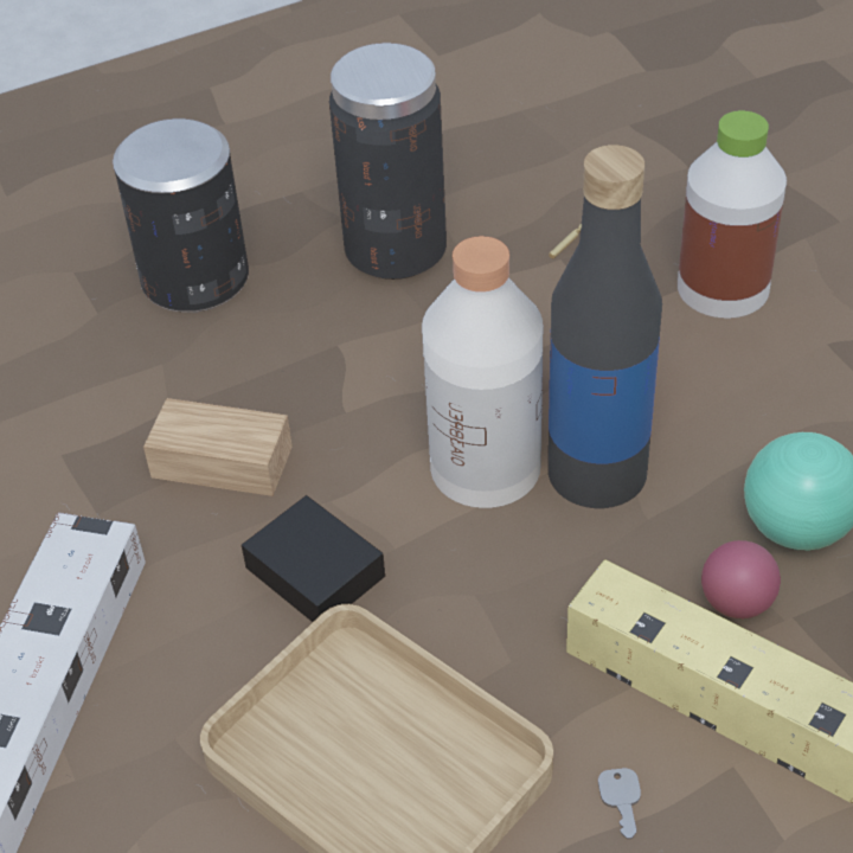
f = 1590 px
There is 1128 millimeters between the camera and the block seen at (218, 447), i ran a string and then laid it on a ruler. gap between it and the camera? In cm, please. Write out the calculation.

Distance from the camera ~ 112.8 cm (given)
No estimate is needed, so the answer is 112.8 cm.
